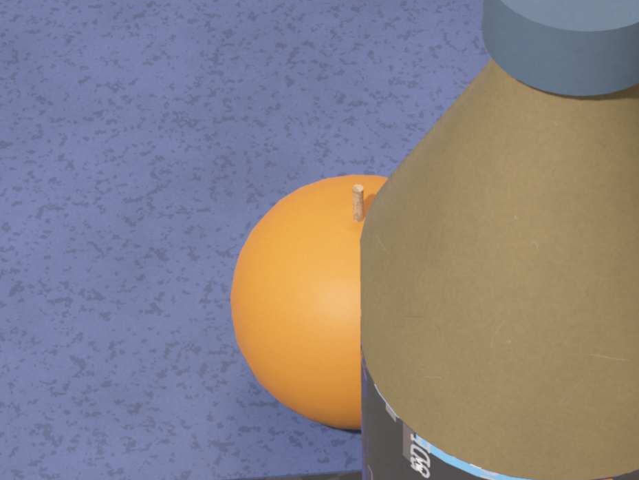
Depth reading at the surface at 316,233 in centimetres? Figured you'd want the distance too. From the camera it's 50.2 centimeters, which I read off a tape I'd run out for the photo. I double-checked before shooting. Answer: 50.2 centimeters
